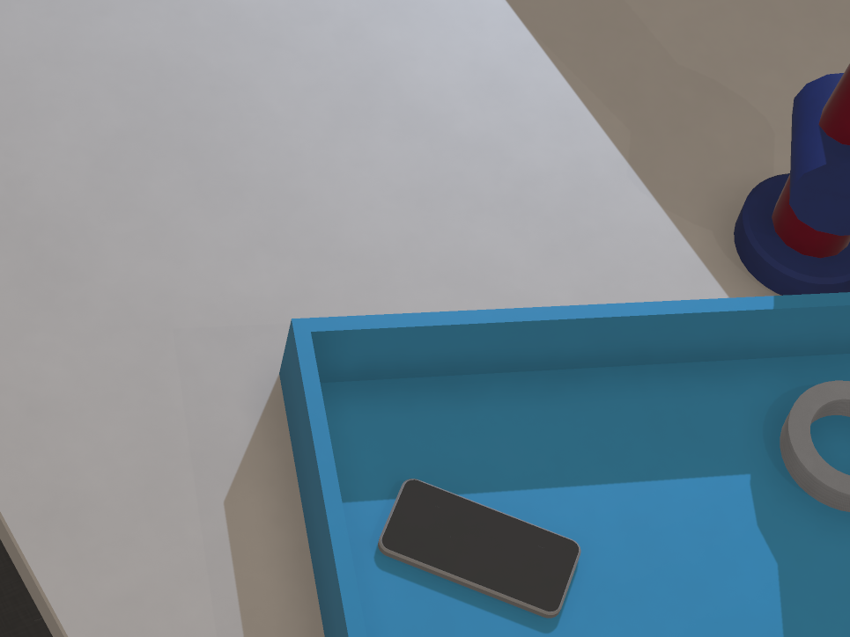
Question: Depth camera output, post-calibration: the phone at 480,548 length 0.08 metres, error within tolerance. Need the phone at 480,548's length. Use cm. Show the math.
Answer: Actual size = 8.0 cm, as given
There's nothing to calculate: the length is 8.0 cm.
